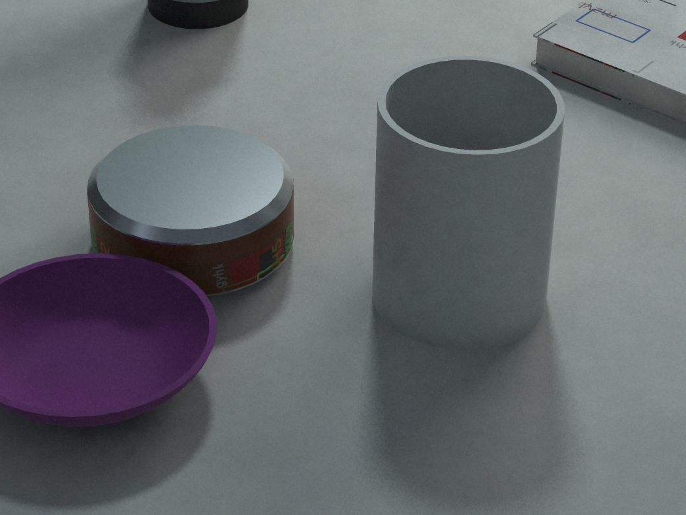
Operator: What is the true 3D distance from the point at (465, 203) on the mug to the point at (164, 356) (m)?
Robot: 0.132 m
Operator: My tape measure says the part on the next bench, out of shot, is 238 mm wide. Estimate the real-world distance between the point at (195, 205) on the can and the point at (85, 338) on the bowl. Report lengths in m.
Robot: 0.07 m
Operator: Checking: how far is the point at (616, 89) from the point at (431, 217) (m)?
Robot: 0.222 m
